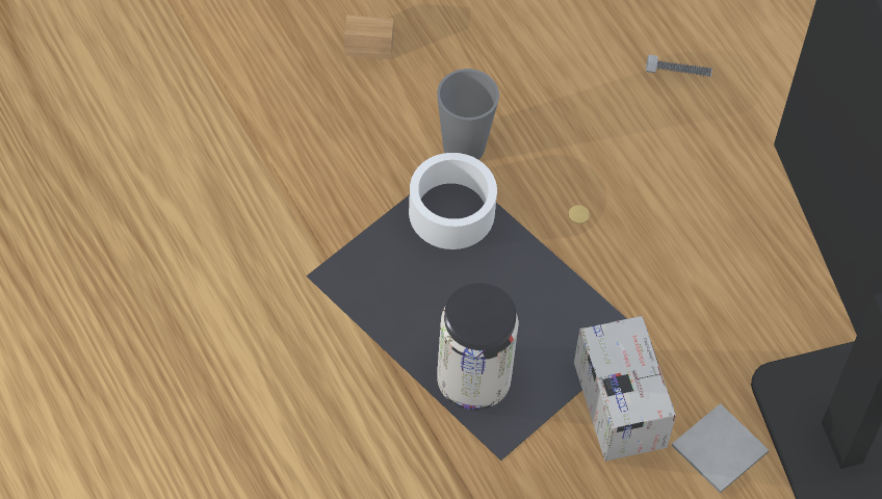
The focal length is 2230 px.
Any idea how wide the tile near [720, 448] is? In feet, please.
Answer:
0.2
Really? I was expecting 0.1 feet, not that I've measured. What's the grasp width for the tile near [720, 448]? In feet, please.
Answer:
0.2
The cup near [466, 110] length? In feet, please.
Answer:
0.3
